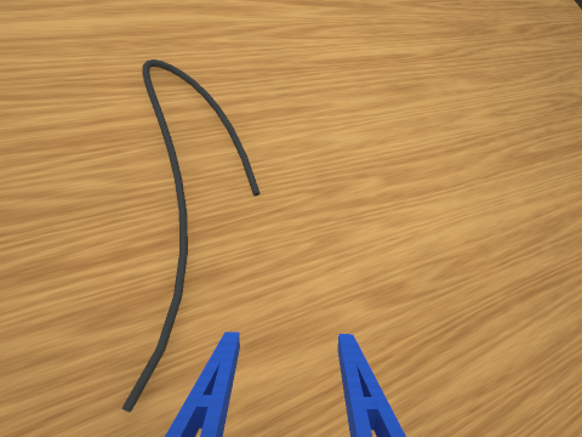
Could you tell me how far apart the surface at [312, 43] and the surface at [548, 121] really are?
25.6 cm
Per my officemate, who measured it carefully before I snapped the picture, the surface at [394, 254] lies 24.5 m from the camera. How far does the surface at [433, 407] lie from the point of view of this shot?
21.1 cm
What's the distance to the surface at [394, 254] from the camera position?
That 24.5 m doesn't fit this picture. I'd estimate 24.5 cm.
